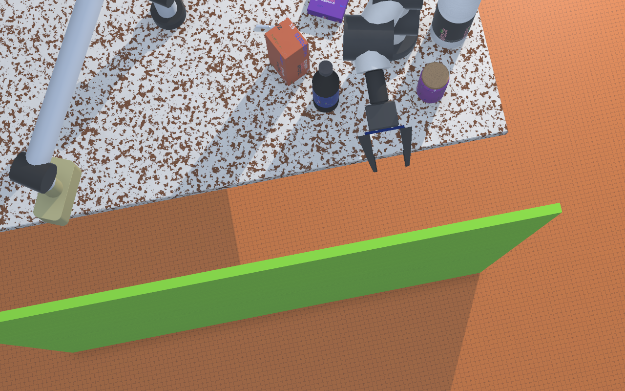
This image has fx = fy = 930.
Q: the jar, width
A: Roughly 0.06 m
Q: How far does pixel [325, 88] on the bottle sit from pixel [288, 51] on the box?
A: Roughly 0.11 m
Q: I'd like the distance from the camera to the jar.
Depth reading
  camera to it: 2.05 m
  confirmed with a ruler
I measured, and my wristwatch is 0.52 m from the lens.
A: 2.05 m
